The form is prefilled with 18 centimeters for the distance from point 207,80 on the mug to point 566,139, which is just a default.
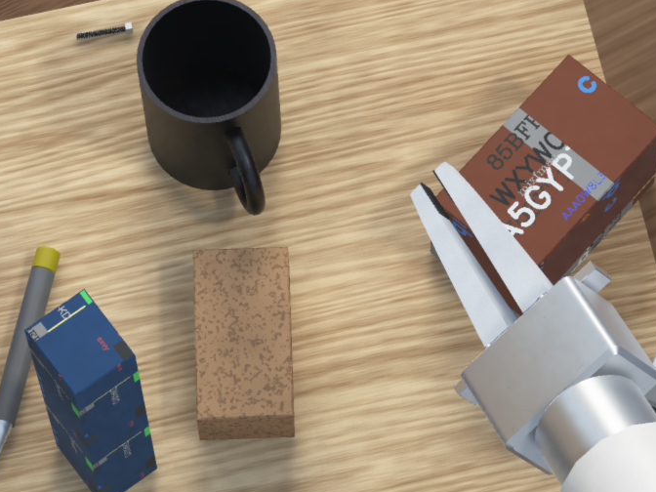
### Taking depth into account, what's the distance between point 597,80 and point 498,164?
Measured in 3D, the distance from point 597,80 to point 498,164 is 7 centimeters.

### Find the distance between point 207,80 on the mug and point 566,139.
The 3D distance between point 207,80 on the mug and point 566,139 comes to 22 centimeters.

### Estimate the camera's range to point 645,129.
Seen from the camera, point 645,129 lies at a depth of 188 centimeters.

